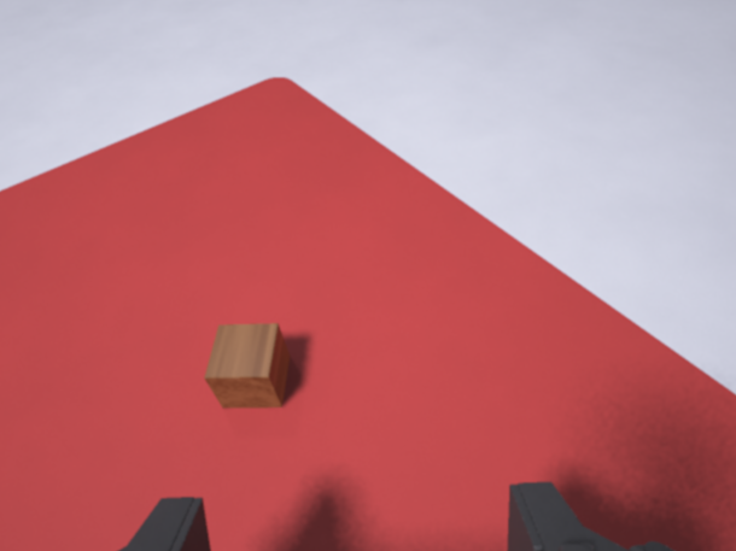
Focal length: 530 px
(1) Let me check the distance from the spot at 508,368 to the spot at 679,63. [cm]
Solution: 28.4 centimeters
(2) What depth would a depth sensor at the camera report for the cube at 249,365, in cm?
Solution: 20.2 centimeters
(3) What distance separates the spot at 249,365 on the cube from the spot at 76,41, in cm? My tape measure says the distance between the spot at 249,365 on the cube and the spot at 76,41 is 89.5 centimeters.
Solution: 89.5 centimeters
